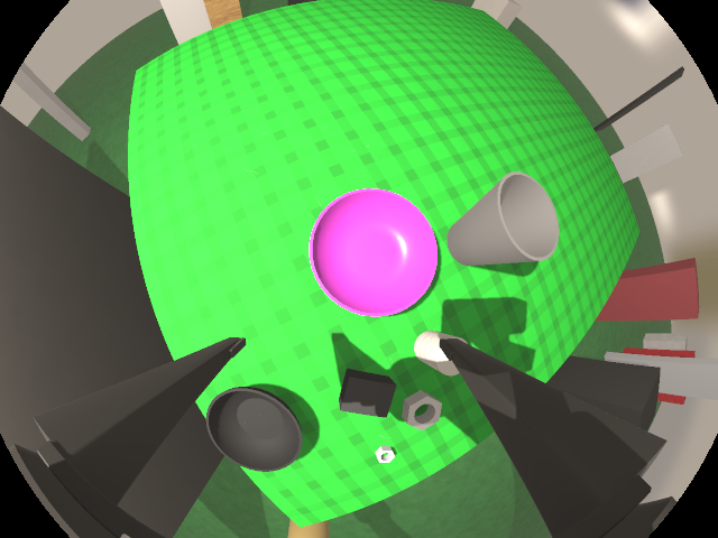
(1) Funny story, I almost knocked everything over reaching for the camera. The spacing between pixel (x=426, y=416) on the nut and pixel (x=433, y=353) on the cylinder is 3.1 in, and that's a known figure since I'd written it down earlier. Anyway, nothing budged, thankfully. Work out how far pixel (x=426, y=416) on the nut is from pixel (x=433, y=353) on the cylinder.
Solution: 3.1 in
